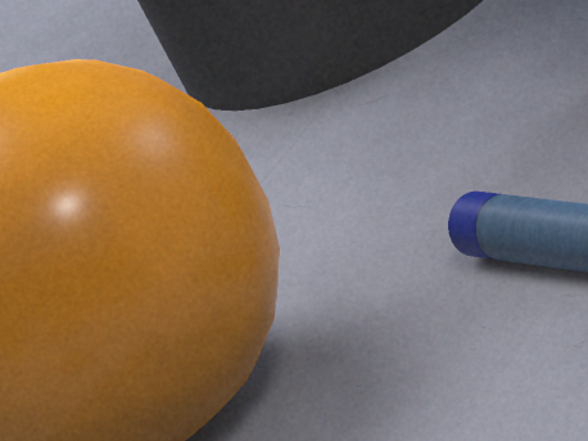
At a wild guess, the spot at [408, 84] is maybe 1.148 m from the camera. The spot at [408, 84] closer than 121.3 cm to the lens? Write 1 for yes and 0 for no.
1
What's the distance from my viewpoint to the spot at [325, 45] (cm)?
95.8 cm
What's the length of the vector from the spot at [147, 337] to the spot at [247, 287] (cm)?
2.2 cm
